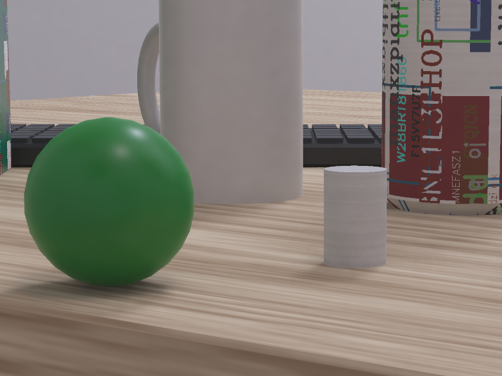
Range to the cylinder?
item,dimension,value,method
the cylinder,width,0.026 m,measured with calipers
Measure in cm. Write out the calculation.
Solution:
True size: about 2.6 cm (your figure)
Edges: (324, 217), (386, 217)
Size in pixels = 386 - 324 = 62 px
Focal length: about 1450 px
Depth = focal length * true size / size in pixels = 1450 * 2.6 / 62 = 60.8 cm
